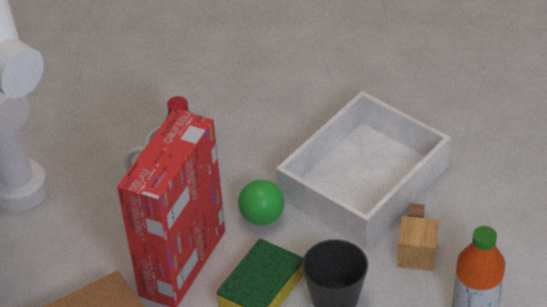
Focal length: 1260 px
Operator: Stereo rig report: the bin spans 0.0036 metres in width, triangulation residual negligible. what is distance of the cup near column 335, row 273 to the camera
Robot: Approximately 1.73 metres.
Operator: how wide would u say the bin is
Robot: 0.0036 metres can't be right. It looks like about 0.22 metres.
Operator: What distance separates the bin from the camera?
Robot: Approximately 1.88 metres.
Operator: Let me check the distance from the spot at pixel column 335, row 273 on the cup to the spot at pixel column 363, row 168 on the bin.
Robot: Approximately 0.22 metres.
